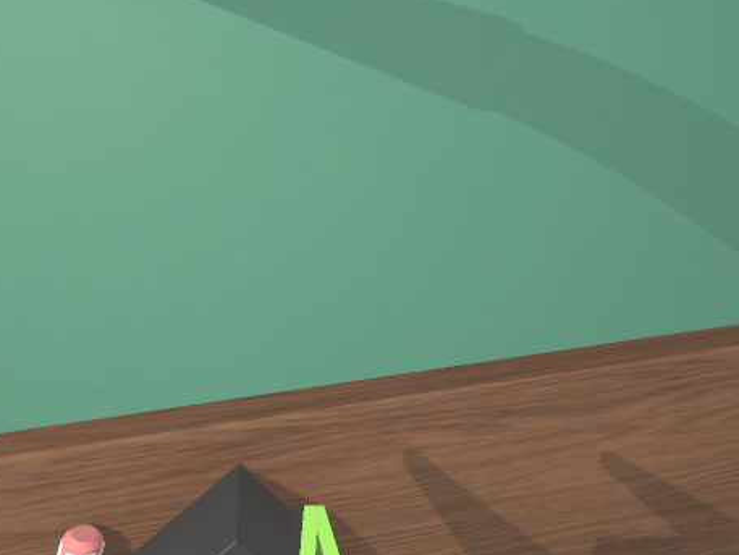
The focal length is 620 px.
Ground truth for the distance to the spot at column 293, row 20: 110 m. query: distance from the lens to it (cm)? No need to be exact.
Roughly 107 cm. The 110 m figure must have the wrong number or unit.

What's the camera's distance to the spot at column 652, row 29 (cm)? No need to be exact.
Around 119 cm.

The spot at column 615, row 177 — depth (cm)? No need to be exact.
Around 126 cm.

